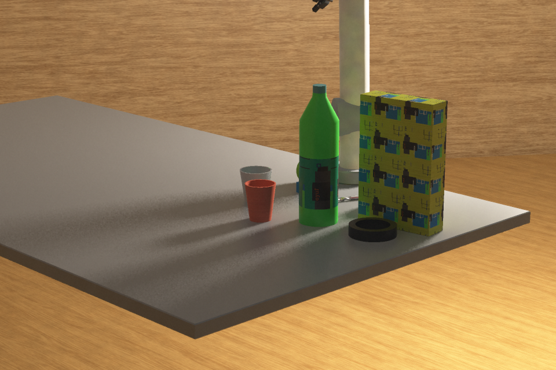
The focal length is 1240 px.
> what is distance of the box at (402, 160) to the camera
Maybe 2.67 m.
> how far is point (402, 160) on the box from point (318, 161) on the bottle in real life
Around 0.18 m, point to point.
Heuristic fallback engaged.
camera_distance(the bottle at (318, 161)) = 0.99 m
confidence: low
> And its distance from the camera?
2.7 m or so.
